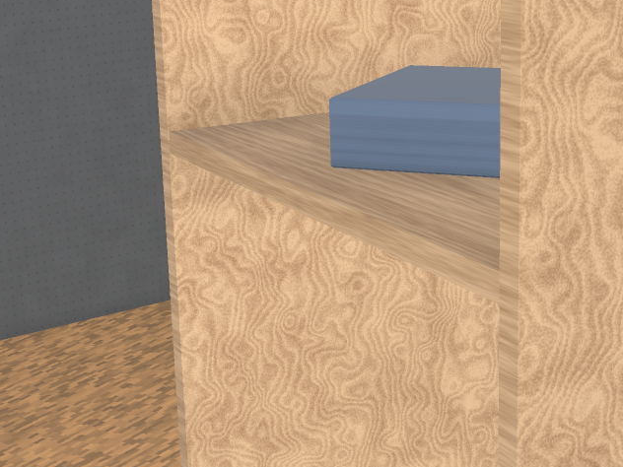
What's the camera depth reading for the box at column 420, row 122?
About 55.1 centimetres
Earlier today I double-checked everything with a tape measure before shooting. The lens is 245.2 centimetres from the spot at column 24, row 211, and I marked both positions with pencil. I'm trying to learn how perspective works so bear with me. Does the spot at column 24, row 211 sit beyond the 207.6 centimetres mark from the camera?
Yes
